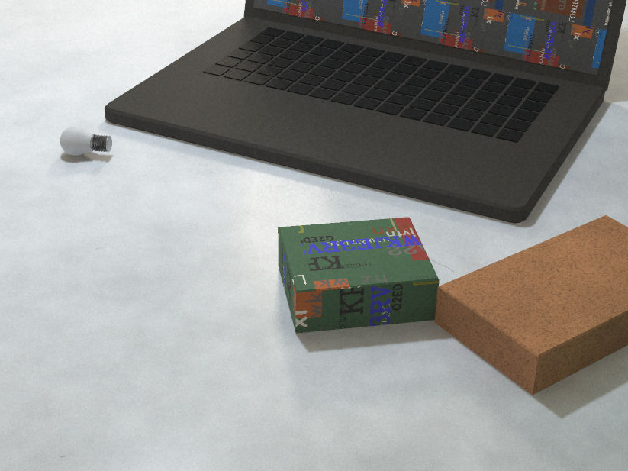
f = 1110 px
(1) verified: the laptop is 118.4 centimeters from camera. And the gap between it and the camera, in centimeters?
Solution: 118.4
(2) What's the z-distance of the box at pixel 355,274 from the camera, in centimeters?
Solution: 84.8
